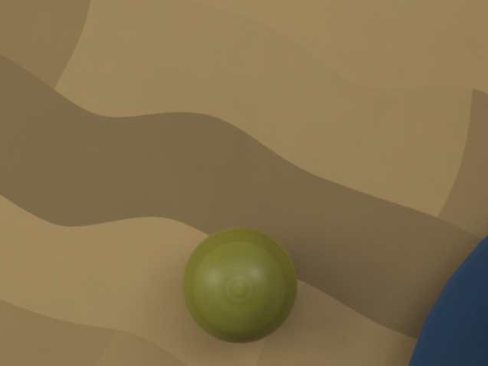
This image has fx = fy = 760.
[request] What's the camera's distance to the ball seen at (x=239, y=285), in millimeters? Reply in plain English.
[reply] Approximately 218 millimeters.
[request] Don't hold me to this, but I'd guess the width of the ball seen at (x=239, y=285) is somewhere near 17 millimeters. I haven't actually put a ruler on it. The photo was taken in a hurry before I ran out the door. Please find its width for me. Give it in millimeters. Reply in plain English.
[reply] That'd be about 35 millimeters.
